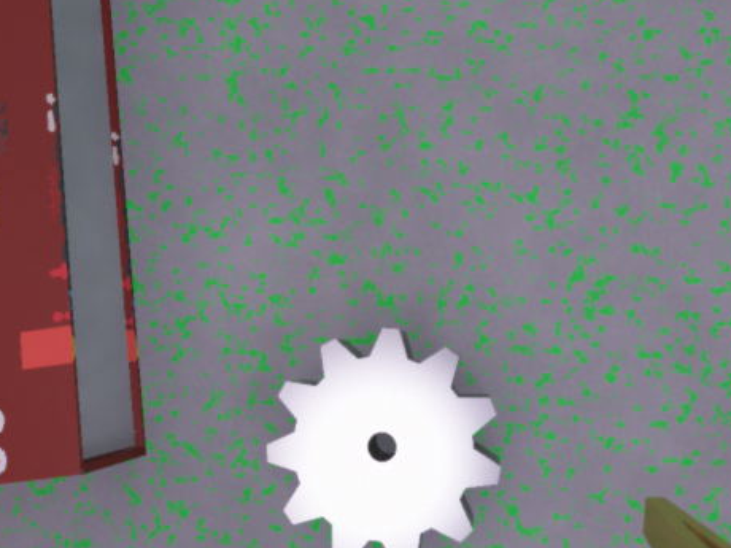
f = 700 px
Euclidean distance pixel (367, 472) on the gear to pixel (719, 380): 7.5 cm
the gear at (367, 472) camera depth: 13.8 cm
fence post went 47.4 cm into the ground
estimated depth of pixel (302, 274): 15.9 cm
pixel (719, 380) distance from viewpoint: 14.2 cm
